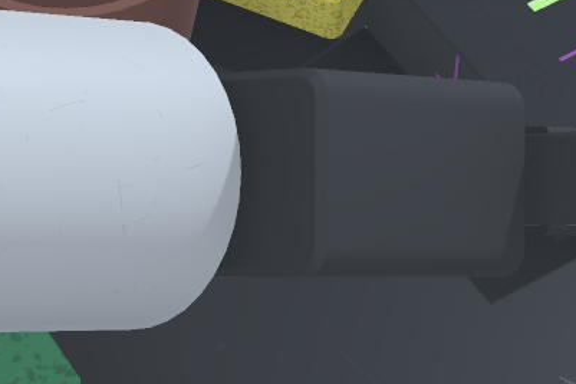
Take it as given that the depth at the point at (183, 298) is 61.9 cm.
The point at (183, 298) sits 61.9 cm from the camera.
